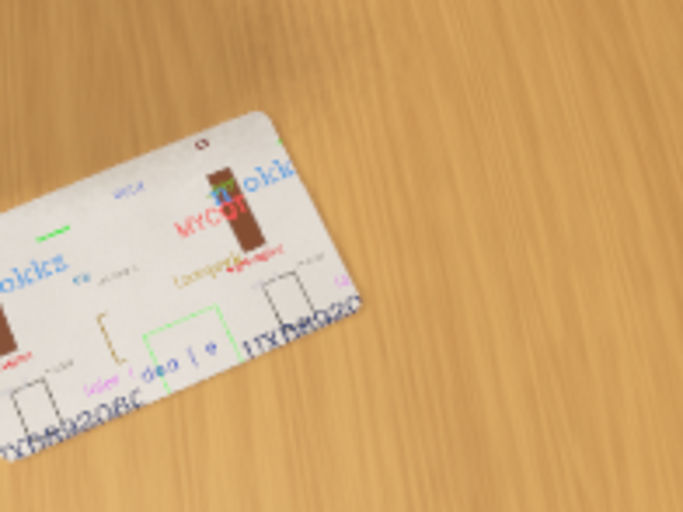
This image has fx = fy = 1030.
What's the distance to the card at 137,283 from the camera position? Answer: Roughly 223mm.
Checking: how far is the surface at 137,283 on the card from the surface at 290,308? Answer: Roughly 34mm.
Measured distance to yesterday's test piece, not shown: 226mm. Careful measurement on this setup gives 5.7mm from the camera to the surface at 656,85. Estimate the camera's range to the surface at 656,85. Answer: About 257mm, going by the photo. Is 5.7mm a typo?
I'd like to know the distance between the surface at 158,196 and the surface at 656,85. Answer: Roughly 131mm.
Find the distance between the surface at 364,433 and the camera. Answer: Roughly 219mm.
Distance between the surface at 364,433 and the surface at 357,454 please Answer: Roughly 5mm.
